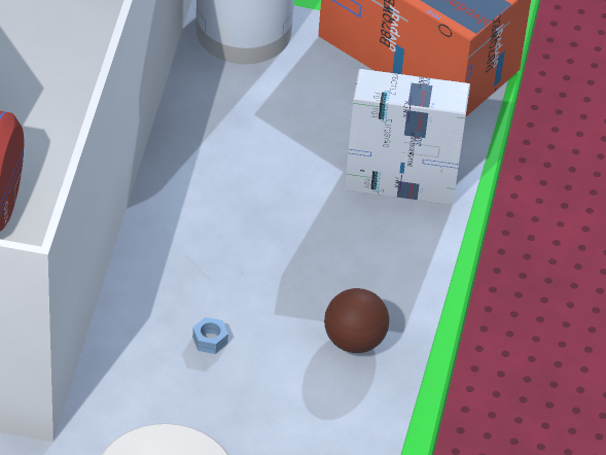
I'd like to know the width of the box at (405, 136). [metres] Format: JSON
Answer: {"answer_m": 0.07}
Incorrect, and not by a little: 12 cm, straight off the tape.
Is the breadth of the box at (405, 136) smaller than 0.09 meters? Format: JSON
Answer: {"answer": false}
